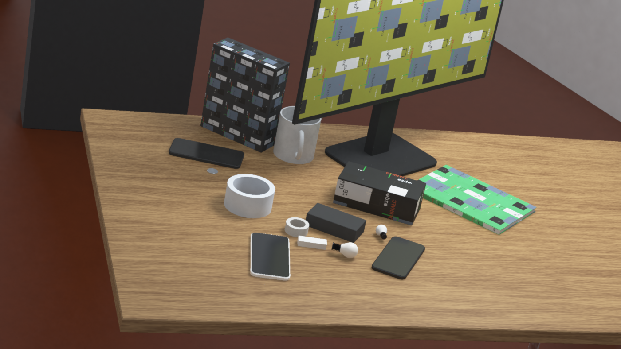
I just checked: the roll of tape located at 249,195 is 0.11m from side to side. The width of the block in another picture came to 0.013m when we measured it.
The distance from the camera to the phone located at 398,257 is 3.7m.
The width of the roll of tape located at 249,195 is 0.11m.
